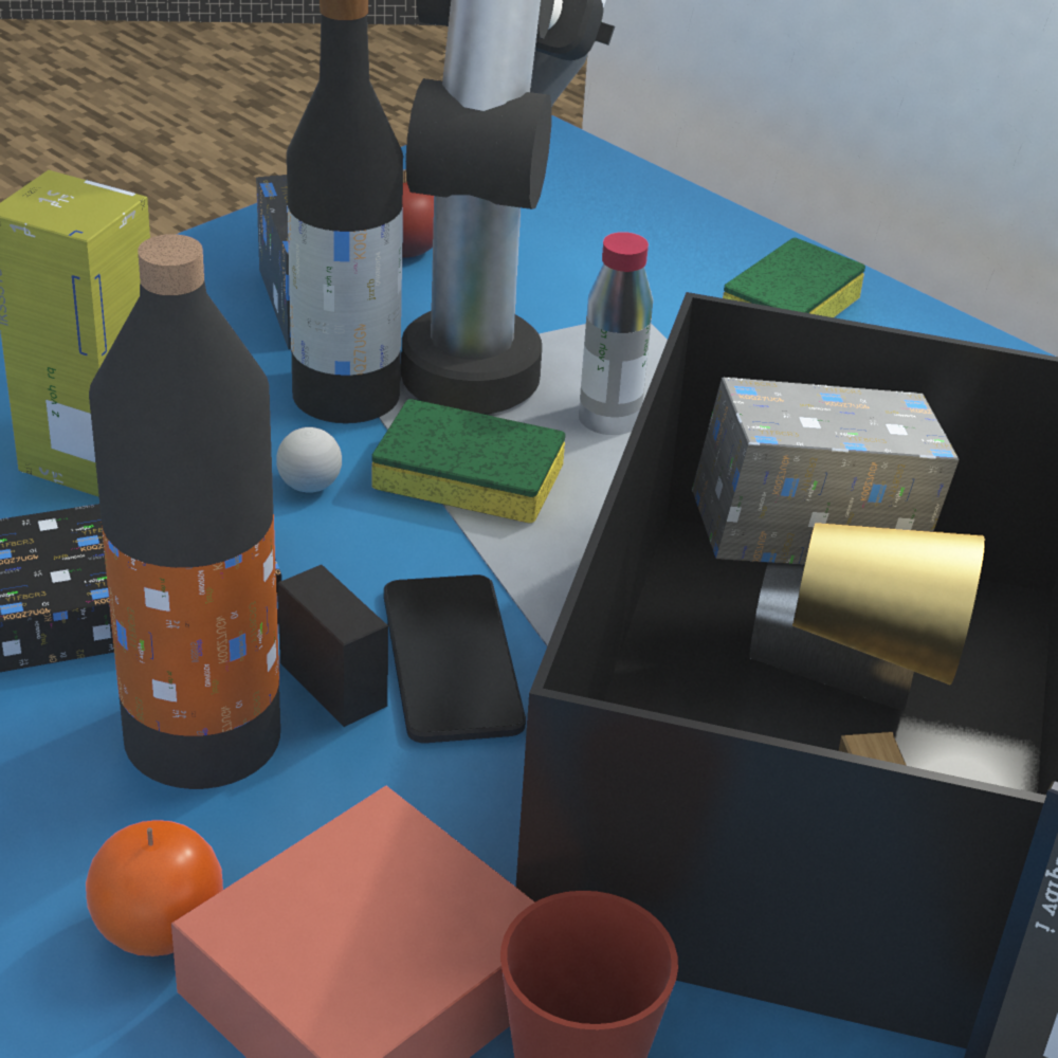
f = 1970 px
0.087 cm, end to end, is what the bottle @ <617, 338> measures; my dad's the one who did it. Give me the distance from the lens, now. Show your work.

0.087 cm can't be right, so I'll go by the picture.
Real span ≈ 14.4 cm
Opposite edges: (608, 434), (626, 233)
Span in pixels = √((626 - 608)² + (434 - 233)²) = 202 px
Depth = focal length · real span / span in pixels = 1970 · 14.4 / 202 = 140.4 cm
